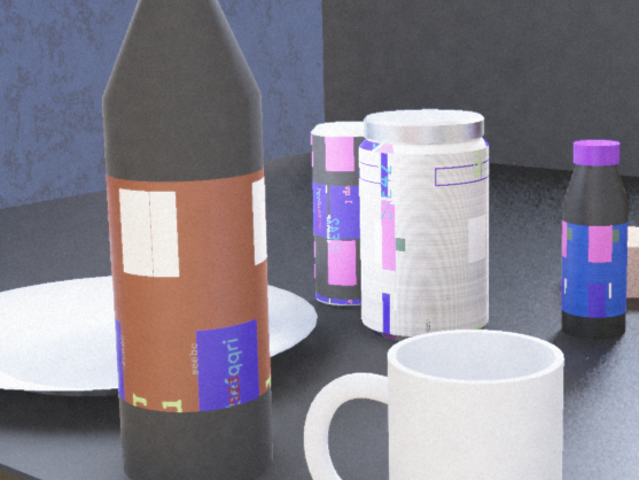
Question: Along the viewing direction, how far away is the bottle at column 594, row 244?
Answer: Roughly 78.7 centimeters

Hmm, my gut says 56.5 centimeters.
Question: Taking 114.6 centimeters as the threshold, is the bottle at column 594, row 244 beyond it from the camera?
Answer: Nope

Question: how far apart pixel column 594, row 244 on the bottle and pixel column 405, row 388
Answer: Roughly 36.3 centimeters

